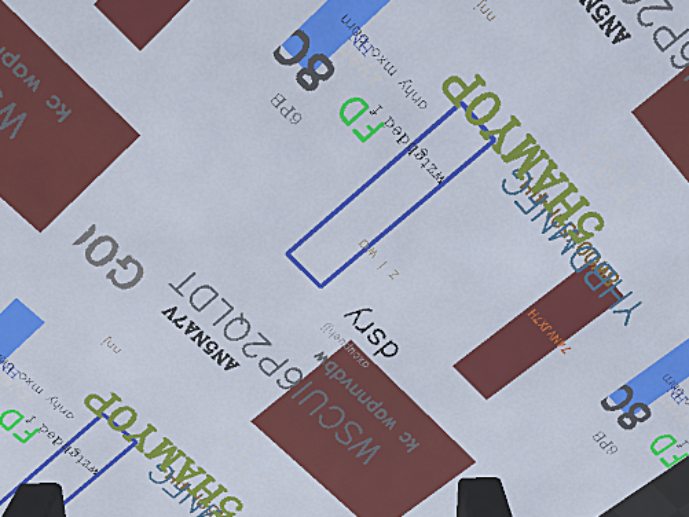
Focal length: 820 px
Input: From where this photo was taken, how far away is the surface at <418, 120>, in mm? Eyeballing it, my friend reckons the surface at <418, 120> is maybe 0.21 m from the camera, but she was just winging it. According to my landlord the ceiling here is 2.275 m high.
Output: 187 millimeters.
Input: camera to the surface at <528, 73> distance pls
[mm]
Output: 183 millimeters.
